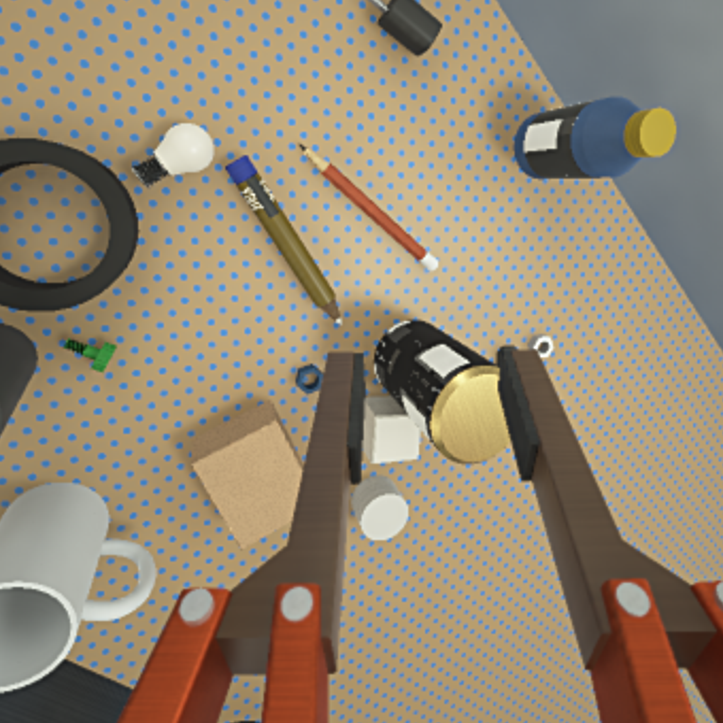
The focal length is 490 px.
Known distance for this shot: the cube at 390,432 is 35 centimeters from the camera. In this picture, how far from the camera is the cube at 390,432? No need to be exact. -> 35 centimeters
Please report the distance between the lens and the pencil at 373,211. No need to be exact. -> about 32 centimeters
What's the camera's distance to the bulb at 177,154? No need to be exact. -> about 26 centimeters
